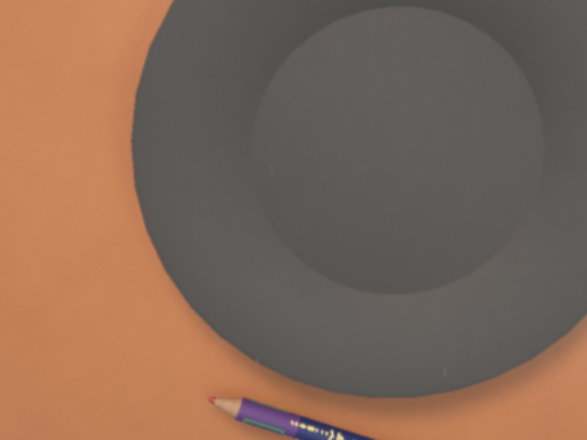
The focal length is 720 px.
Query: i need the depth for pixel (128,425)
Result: 376 millimetres
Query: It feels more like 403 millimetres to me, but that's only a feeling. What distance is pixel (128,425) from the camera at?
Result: 376 millimetres
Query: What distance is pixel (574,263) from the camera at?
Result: 326 millimetres
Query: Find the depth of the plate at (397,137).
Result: 320 millimetres
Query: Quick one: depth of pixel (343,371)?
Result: 345 millimetres
